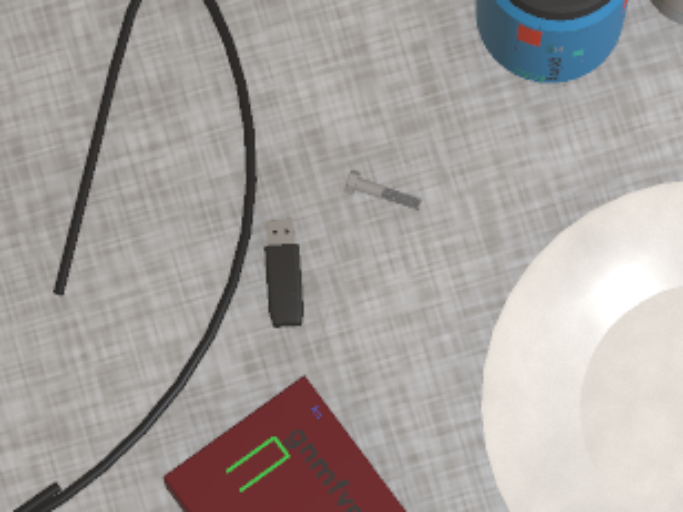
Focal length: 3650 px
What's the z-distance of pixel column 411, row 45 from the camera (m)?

1.62m.

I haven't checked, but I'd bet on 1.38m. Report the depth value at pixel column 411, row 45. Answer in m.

1.62m.

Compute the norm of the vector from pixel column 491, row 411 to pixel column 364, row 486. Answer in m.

0.07m.

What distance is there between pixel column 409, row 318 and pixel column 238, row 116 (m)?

0.12m.

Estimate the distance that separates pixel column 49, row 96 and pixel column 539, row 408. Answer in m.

0.26m.

